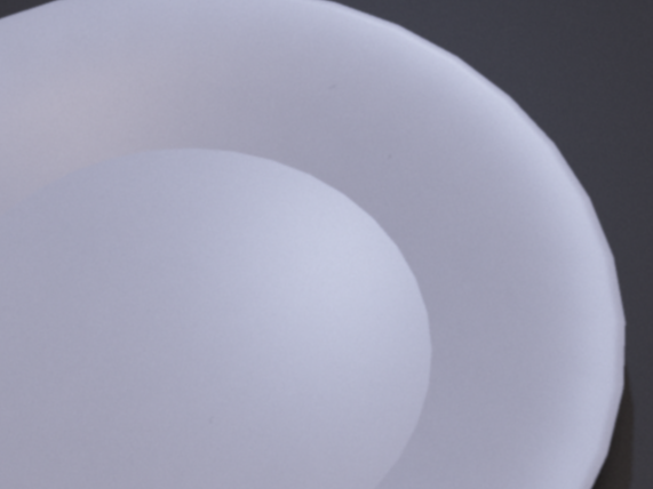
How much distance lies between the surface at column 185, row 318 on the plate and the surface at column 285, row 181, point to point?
Around 53 mm, point to point.
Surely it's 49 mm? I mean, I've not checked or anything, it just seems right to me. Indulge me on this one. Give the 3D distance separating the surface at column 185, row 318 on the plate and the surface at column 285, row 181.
About 53 mm, straight-line.
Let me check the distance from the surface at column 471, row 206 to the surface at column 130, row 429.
Straight line: 113 mm.
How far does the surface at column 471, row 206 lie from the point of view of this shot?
Looks like 627 mm.
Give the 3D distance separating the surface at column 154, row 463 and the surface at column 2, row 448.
It comes to 40 mm.
